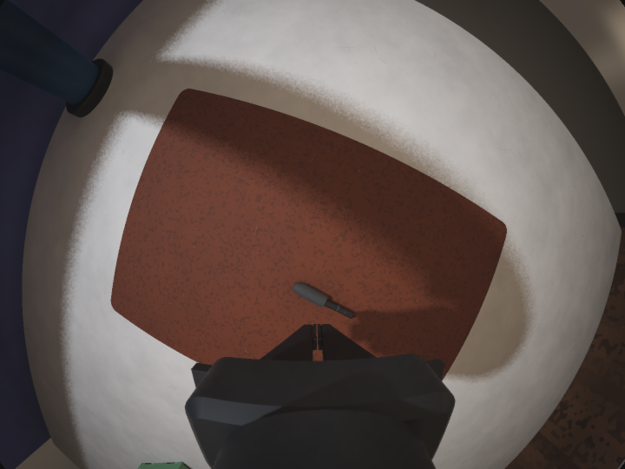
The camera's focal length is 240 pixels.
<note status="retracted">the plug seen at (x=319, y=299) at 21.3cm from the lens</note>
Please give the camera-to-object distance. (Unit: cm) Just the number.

19.9

